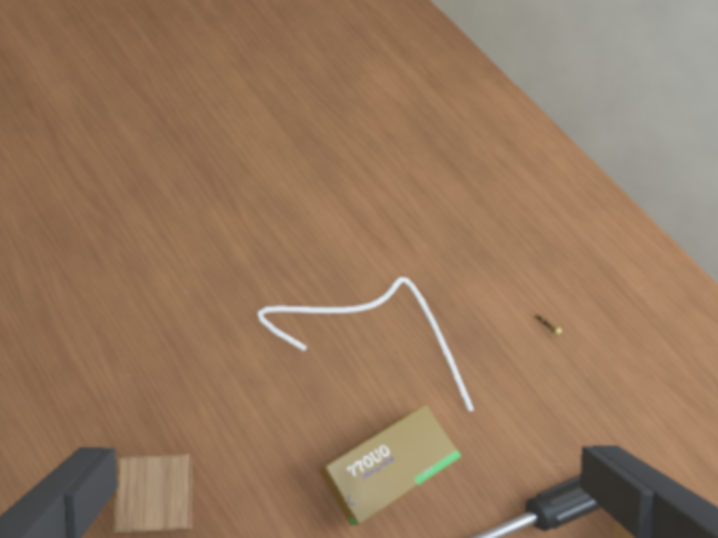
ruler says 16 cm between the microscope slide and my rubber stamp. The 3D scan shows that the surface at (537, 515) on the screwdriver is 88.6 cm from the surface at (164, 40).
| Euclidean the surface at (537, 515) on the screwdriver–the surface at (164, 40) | 88.6 cm. |
